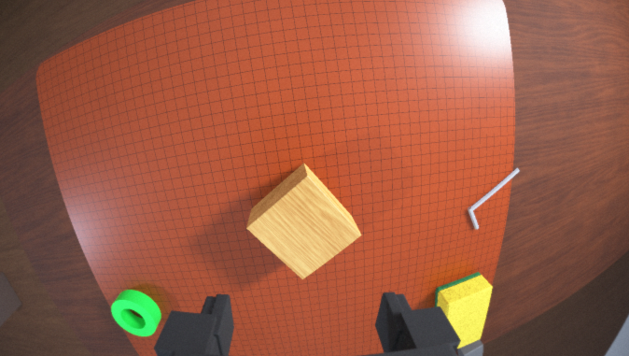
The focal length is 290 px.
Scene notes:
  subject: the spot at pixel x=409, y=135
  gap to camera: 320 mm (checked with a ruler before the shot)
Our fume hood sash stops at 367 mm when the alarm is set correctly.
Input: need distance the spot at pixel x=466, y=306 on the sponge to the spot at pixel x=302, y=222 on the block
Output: Around 285 mm.
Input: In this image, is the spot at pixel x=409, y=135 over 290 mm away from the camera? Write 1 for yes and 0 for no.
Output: 1
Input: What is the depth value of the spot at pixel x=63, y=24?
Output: Around 999 mm.
